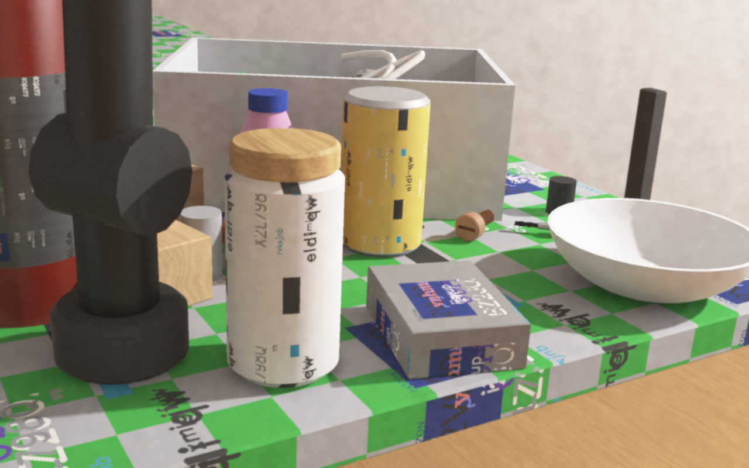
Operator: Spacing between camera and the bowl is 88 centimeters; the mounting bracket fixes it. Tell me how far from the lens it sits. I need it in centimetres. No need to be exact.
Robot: 88 centimeters
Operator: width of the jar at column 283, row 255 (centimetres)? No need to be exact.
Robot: roughly 8 centimeters
